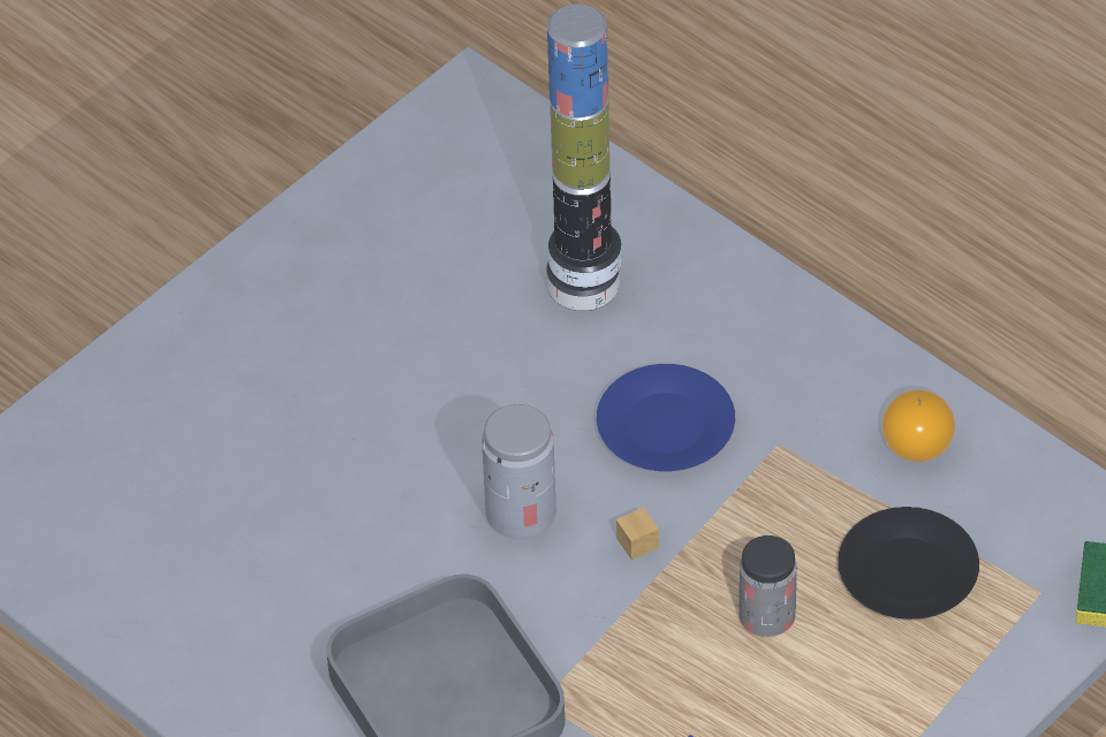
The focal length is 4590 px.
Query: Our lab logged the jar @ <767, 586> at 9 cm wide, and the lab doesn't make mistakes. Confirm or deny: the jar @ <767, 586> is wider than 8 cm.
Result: Yes
